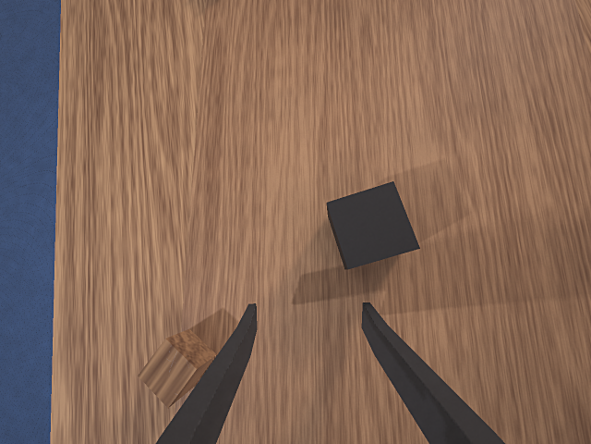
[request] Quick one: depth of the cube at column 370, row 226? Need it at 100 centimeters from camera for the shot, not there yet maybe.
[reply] 14.5 centimeters
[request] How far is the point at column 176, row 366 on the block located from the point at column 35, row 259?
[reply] 170.3 centimeters
